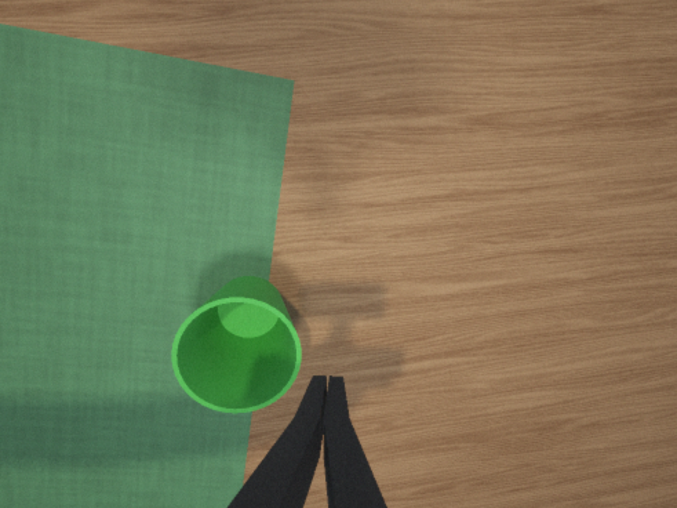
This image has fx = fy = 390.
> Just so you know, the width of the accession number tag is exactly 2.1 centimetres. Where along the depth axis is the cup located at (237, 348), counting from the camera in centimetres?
30.2
